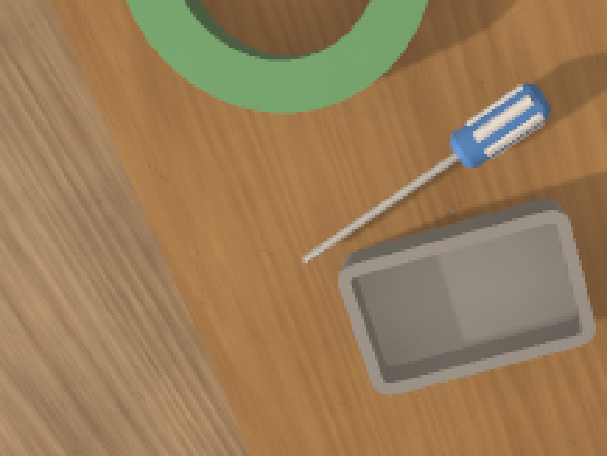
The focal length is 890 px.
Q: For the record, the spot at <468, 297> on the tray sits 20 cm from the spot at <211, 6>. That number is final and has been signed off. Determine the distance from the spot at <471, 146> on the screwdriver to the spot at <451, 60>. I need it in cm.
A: ~4.7 cm.
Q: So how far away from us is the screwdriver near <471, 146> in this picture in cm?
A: ~43.9 cm.
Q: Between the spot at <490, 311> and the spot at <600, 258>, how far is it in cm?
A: ~6.6 cm.
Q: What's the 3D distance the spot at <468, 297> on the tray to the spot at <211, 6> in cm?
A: 20 cm.
